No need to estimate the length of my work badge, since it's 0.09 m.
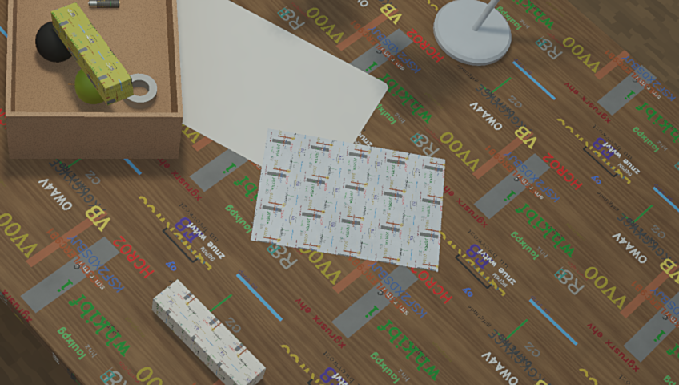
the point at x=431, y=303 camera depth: 2.02 m
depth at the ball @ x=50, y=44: 2.07 m
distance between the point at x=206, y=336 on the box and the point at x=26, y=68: 0.56 m
